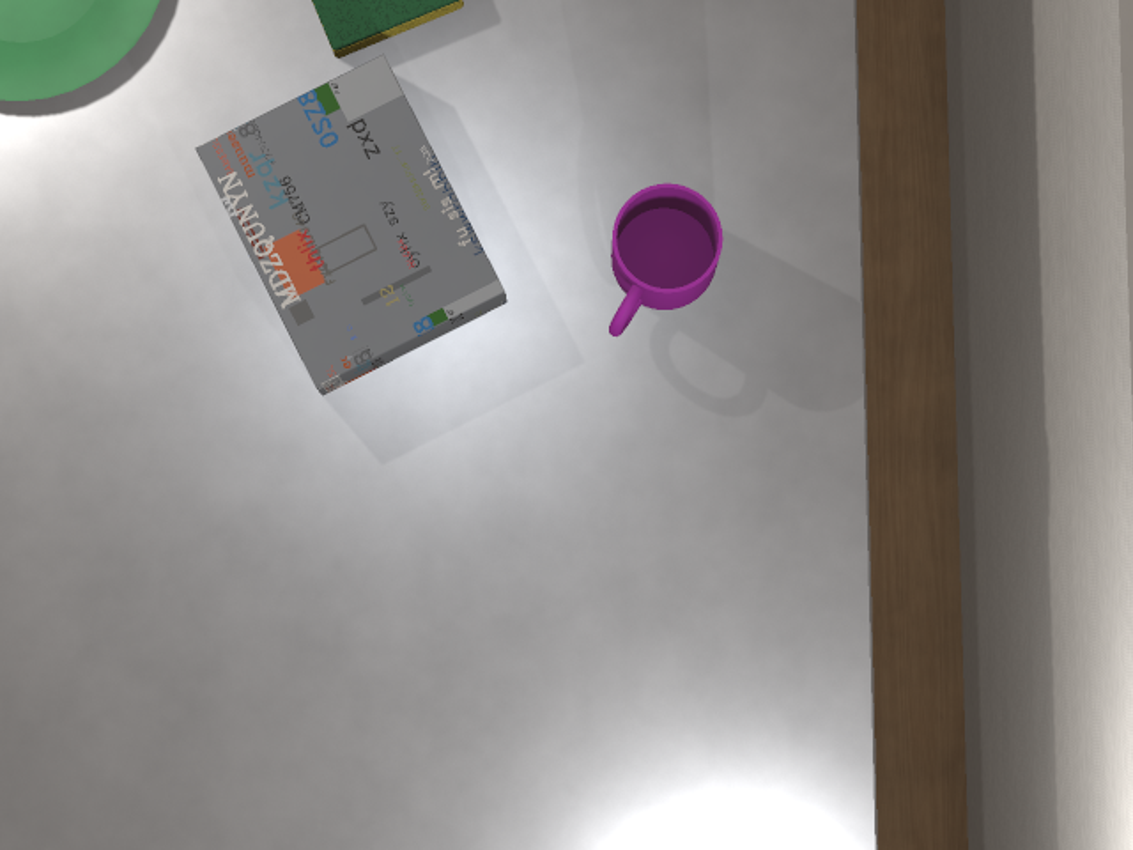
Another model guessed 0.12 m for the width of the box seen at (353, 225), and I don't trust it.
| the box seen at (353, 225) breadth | 0.15 m |
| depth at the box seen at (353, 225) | 2.32 m |
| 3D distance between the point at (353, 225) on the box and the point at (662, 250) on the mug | 0.24 m |
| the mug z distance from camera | 2.38 m |
